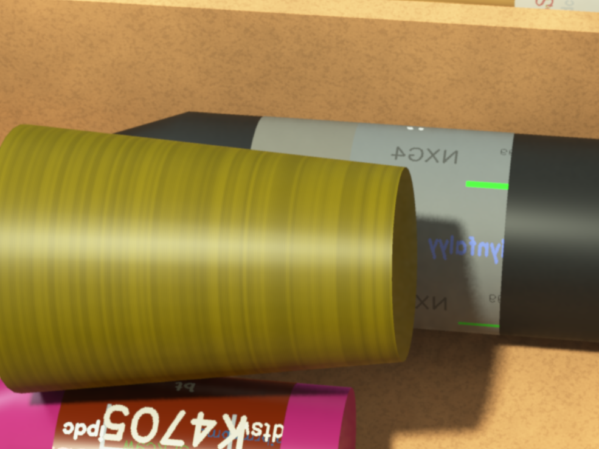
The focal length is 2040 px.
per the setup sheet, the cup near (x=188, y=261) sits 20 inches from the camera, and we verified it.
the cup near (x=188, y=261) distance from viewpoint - 20 inches
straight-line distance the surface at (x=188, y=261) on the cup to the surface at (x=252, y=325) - 0.9 inches
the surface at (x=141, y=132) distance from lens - 24.3 inches
